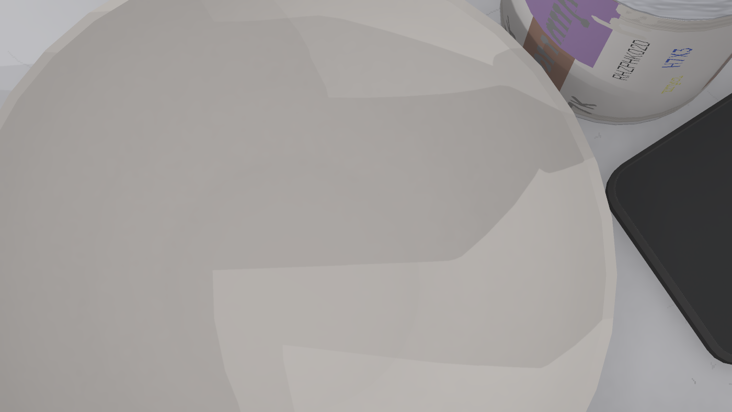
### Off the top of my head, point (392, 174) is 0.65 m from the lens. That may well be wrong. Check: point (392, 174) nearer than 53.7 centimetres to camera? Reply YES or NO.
YES

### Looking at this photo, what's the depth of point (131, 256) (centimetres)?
43.1

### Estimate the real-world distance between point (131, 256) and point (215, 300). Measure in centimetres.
2.9

